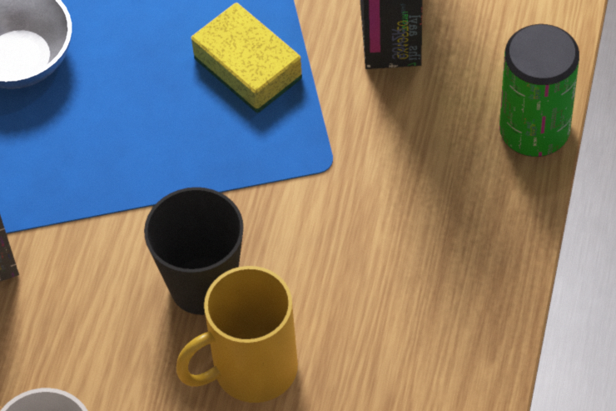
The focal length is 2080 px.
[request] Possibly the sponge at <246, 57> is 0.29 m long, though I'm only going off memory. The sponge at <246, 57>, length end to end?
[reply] Roughly 0.1 m
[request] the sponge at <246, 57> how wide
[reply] Roughly 0.07 m
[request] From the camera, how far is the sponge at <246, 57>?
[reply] Roughly 1.95 m
